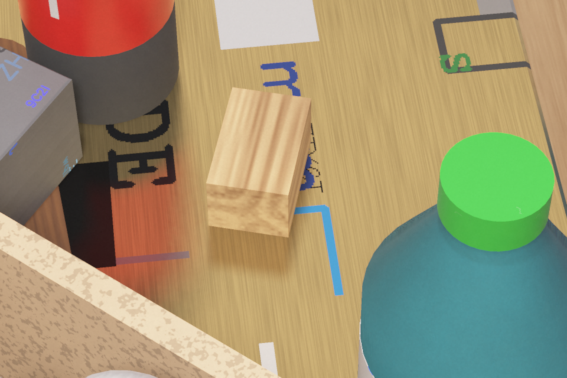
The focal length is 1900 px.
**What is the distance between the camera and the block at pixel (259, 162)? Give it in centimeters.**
70.4

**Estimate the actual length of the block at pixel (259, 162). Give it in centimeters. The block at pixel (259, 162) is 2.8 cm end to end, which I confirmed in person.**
2.8

